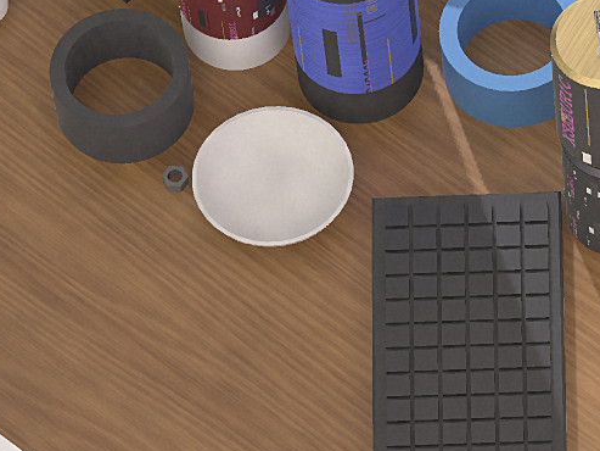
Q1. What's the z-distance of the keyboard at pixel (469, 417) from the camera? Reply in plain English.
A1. About 15.6 feet from the camera.

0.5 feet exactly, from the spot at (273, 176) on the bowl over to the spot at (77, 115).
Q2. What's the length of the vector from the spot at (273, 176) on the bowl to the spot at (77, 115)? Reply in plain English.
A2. That's given as 0.5 feet.

